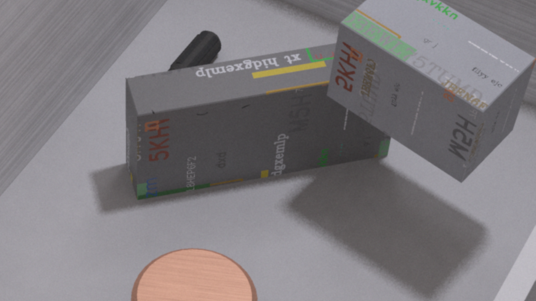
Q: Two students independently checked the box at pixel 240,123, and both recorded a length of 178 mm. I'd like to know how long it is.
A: 178 mm
